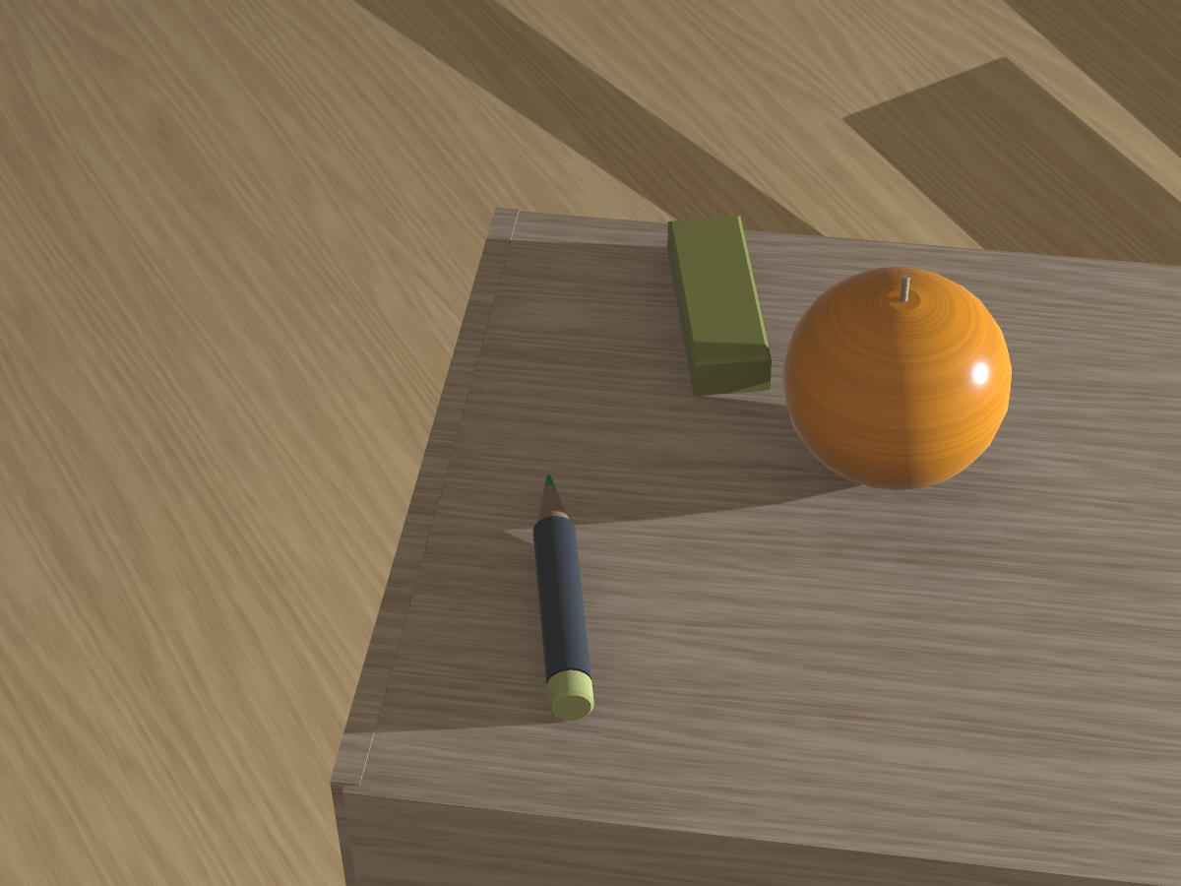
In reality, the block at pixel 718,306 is 30 millimetres wide.
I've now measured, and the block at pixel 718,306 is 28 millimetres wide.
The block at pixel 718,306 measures 28 millimetres across.
